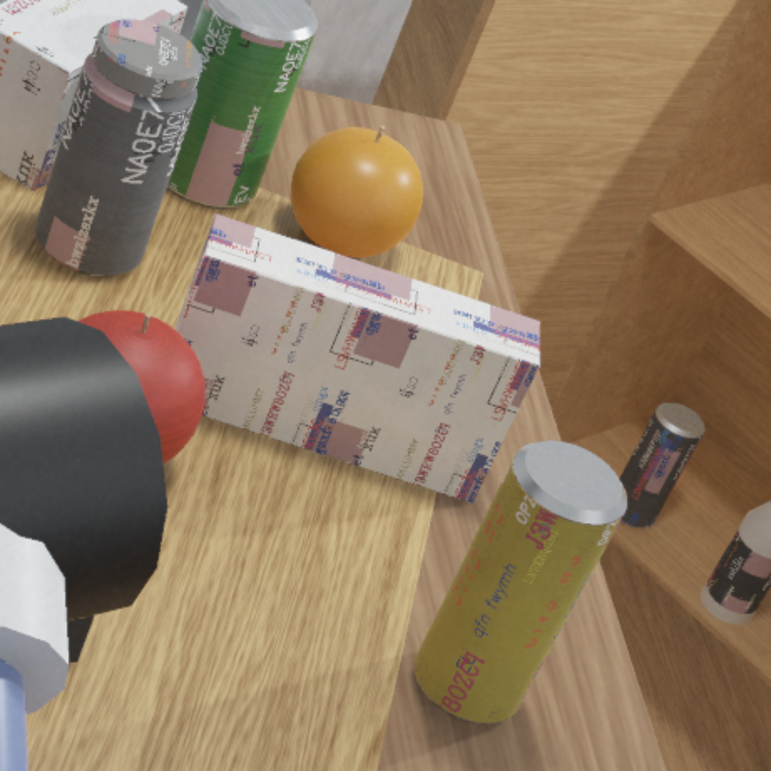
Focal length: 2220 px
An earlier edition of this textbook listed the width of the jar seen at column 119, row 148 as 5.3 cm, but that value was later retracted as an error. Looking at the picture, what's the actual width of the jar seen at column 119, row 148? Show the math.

Distance from the camera ≈ 116.8 cm
Opposite edges: (63, 130), (173, 166)
Apparent span = √((173 - 63)² + (166 - 130)²) = 116 px
Physical span = distance from the camera × apparent span / focal length = 116.8 × 116 / 2220 = 6.1 cm
